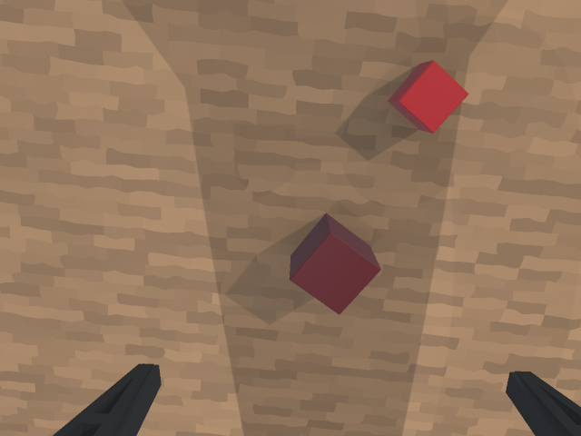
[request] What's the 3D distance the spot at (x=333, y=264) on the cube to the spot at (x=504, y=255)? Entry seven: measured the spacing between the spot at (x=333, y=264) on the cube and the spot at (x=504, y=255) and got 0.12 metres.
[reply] 0.12 metres
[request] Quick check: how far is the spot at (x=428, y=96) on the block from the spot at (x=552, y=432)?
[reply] around 0.155 metres
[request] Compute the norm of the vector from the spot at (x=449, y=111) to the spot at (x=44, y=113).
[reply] around 0.232 metres
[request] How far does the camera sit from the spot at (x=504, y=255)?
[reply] around 0.253 metres
